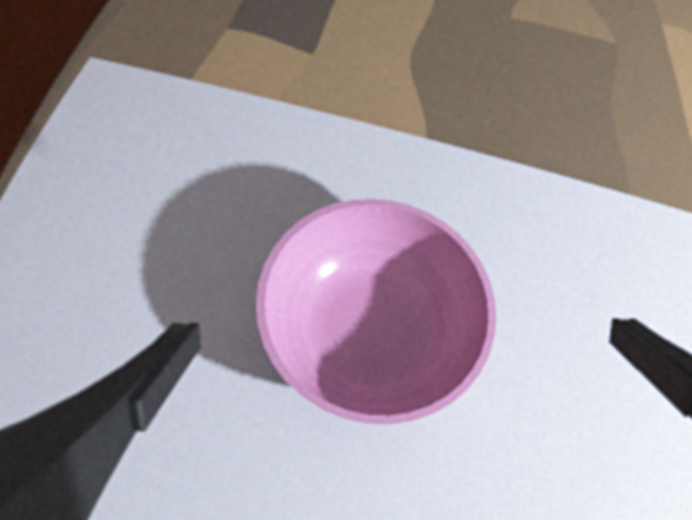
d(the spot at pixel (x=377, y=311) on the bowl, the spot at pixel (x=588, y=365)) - 9 cm
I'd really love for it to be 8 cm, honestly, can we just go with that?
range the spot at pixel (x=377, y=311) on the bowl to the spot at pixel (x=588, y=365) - 9 cm
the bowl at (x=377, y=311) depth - 23 cm
